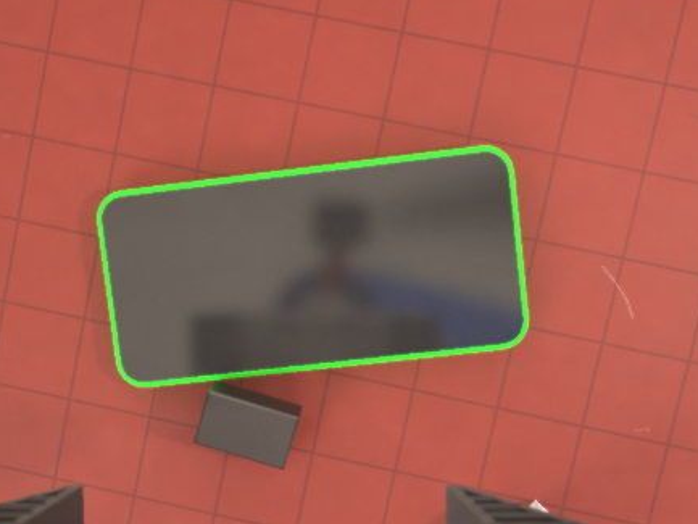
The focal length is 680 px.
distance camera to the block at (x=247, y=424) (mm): 222
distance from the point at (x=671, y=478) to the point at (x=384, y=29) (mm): 183
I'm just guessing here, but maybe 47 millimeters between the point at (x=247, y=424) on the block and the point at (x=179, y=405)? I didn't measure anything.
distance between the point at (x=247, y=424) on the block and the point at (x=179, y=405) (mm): 31
